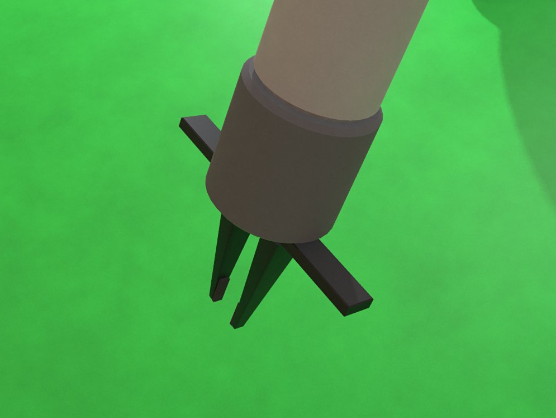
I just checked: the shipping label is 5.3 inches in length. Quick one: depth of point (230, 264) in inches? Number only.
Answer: 15.1
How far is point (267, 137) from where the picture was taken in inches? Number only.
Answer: 11.9
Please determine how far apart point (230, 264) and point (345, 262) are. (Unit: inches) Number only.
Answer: 8
